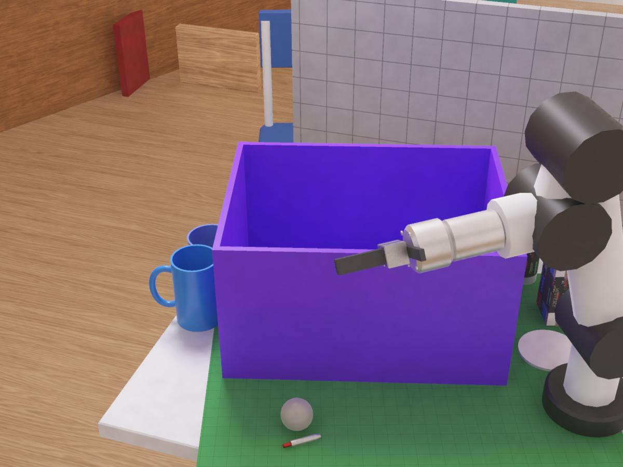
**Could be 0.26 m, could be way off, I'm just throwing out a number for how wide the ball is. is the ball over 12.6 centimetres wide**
No.

